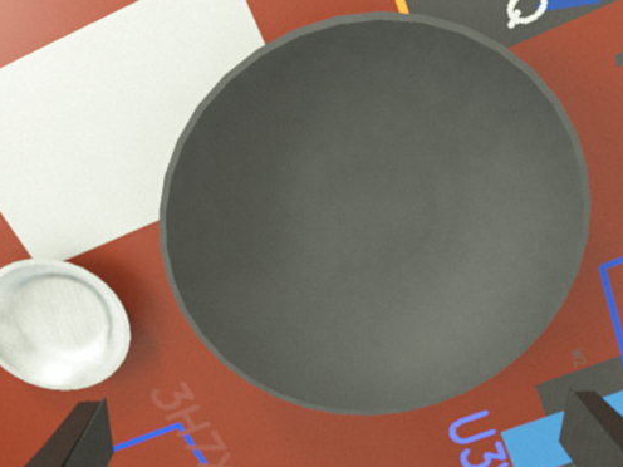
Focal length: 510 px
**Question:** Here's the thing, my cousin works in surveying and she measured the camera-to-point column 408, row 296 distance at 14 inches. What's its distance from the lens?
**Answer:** 14 inches.

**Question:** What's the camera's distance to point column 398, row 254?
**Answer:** 13.7 inches from the camera.

